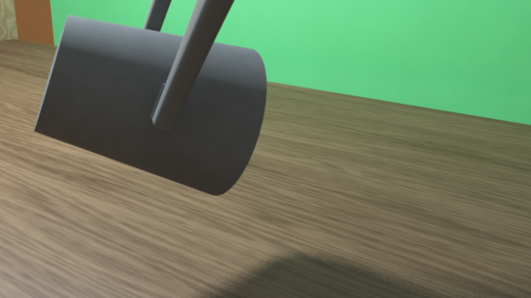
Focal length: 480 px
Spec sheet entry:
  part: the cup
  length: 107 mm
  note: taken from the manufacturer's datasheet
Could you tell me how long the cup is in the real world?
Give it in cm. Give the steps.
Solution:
Actual size ≈ 10.7 cm (as stated)
Answer: 10.7 cm
